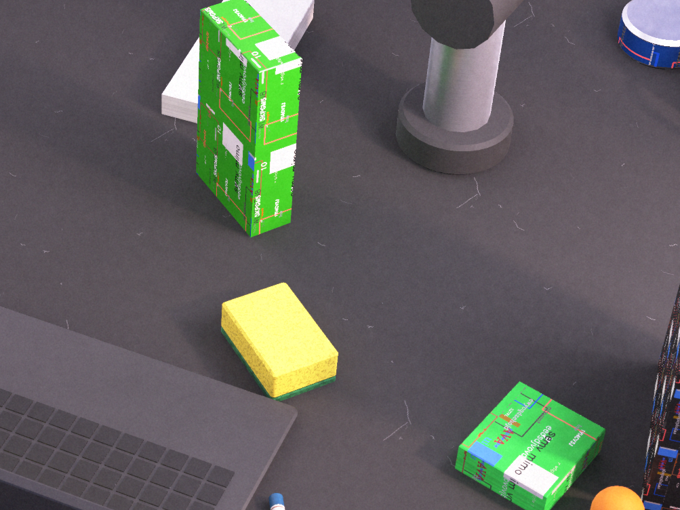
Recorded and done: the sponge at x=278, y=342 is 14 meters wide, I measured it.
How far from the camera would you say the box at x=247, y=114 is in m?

Roughly 1.54 meters from the viewpoint.

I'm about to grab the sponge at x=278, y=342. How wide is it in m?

14 meters can't be right. It looks like about 0.07 meters.

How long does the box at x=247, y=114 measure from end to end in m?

It's 0.2 meters long.

